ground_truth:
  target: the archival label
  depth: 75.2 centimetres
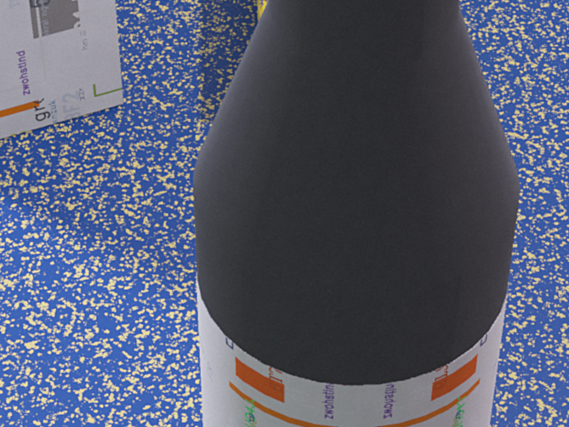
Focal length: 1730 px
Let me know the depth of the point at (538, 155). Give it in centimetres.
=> 53
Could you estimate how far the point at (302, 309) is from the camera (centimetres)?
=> 30.1
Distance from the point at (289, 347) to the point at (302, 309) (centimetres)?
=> 1.1
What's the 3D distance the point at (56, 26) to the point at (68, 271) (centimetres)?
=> 7.5
